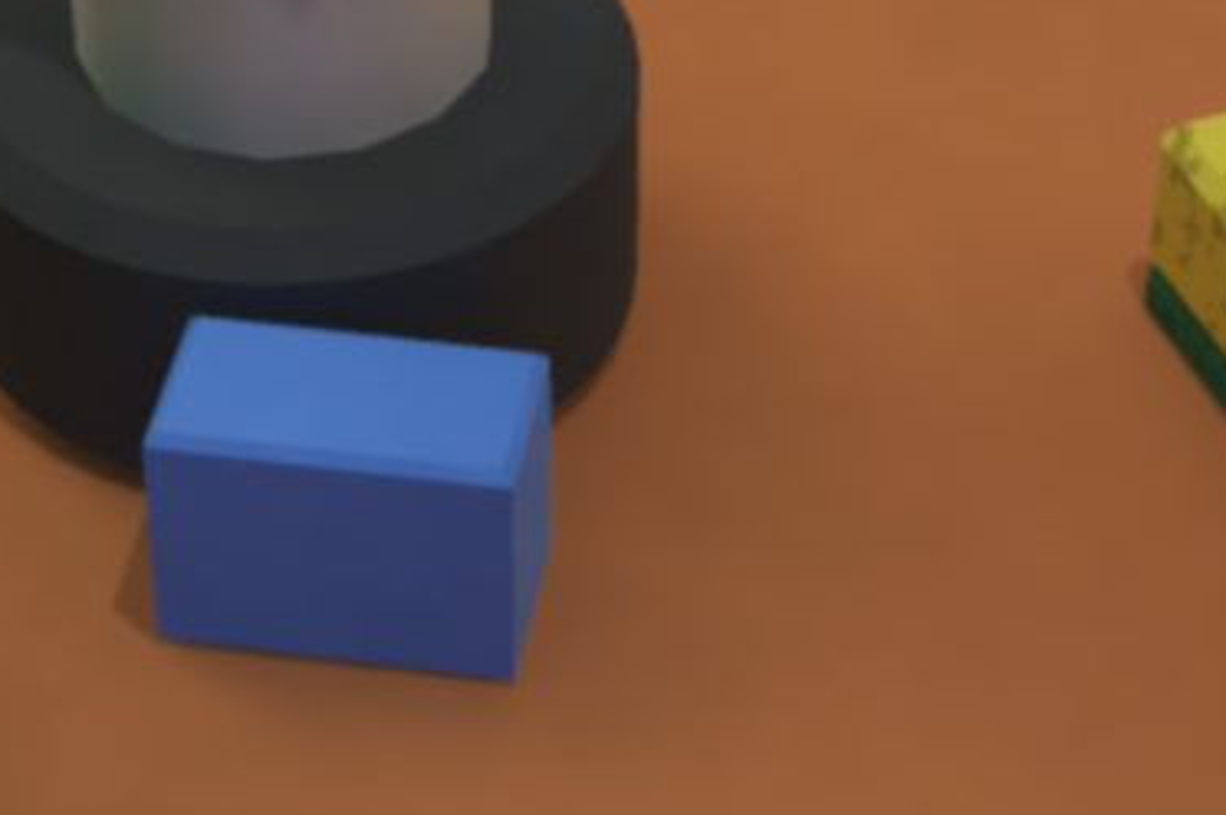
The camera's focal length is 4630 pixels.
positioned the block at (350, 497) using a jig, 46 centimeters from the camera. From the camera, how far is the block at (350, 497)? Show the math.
Depth = 46.0 cm (given)
There's nothing to calculate: the depth is 46.0 cm.
